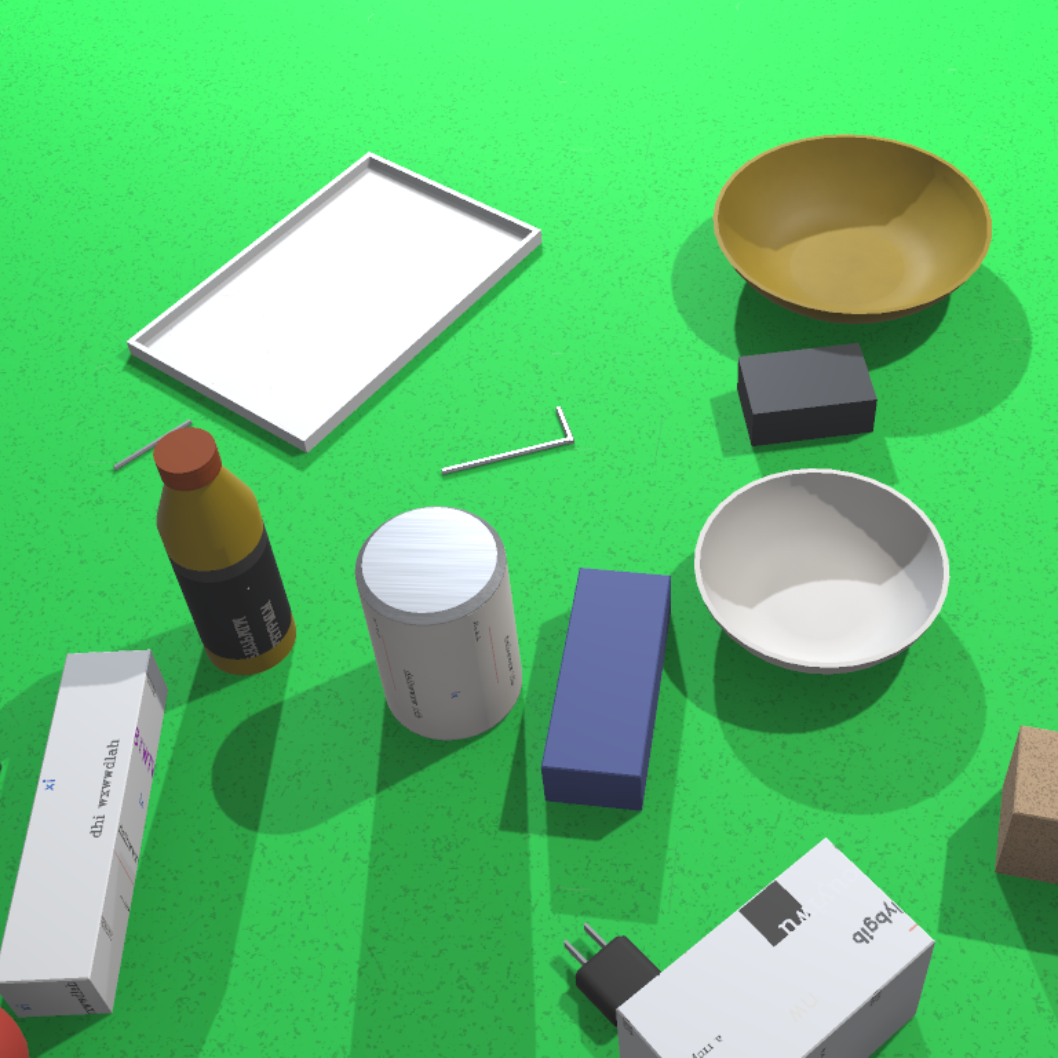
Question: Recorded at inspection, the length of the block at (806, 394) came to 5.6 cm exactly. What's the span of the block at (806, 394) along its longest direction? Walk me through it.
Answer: Actual span = 5.6 cm, as given
There's nothing to calculate: the length is 5.6 cm.
